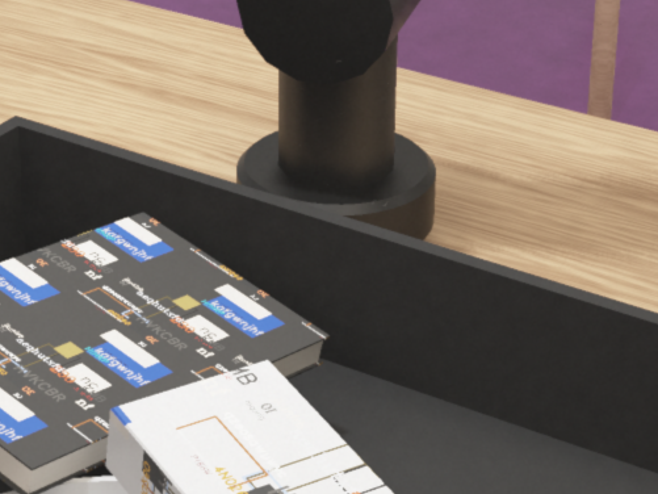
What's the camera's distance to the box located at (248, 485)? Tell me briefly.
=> Depth: 83.1 centimeters.
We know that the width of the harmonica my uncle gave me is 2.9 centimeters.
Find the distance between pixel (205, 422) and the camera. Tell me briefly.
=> About 85.8 centimeters.
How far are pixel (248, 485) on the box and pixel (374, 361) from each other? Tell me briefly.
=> It's about 21.8 centimeters.
